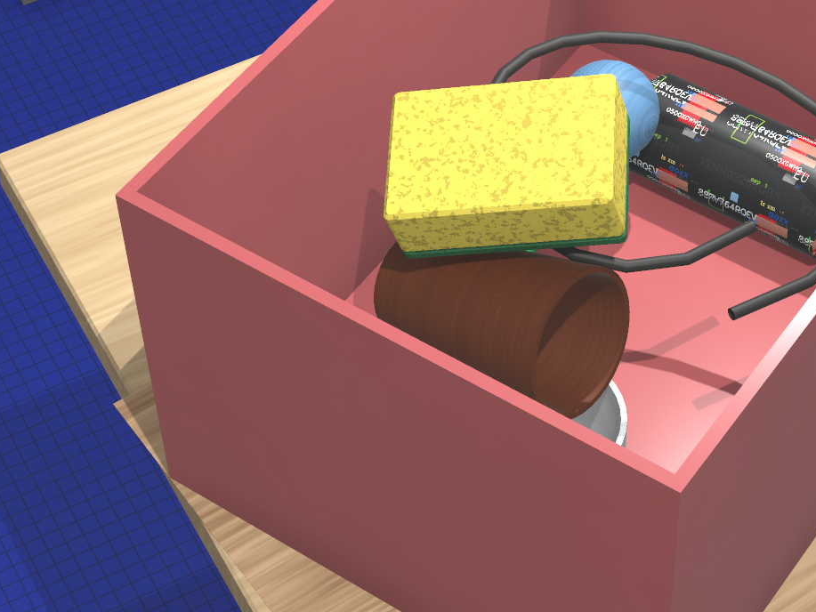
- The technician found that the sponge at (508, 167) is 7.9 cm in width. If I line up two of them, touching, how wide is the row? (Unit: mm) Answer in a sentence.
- Going by the figure you gave, it's 158 mm.
